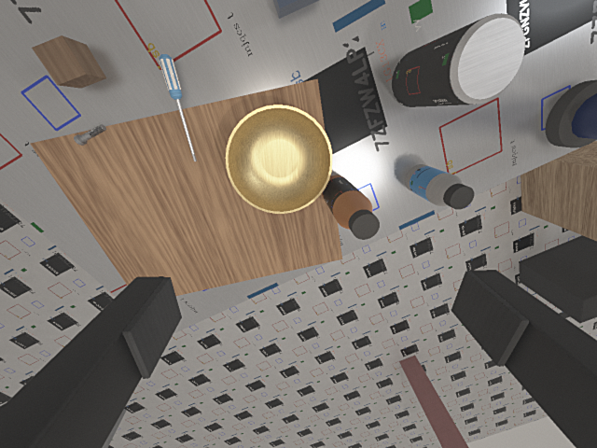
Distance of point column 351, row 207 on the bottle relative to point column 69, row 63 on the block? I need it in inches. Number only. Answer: 13.1
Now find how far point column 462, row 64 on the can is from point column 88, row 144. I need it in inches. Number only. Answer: 17
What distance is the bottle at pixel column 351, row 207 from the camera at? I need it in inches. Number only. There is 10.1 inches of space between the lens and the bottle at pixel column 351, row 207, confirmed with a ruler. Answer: 10.1
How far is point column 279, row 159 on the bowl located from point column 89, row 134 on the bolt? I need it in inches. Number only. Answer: 9.4
